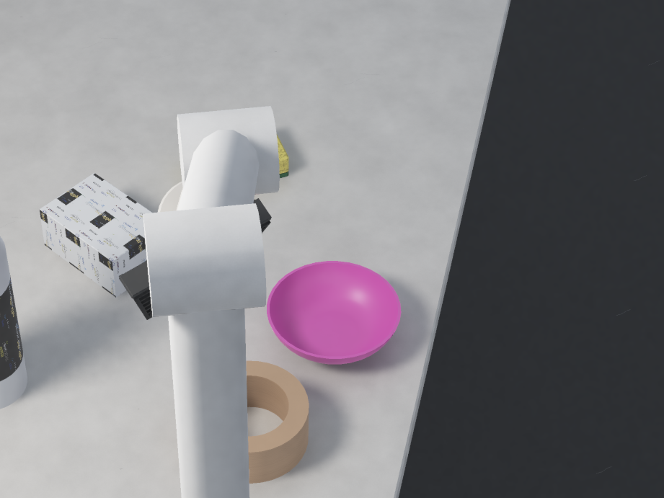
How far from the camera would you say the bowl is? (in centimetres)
175
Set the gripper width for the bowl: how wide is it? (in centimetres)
14
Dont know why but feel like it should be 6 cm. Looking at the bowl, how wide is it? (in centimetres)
14
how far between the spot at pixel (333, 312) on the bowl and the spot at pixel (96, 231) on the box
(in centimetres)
26
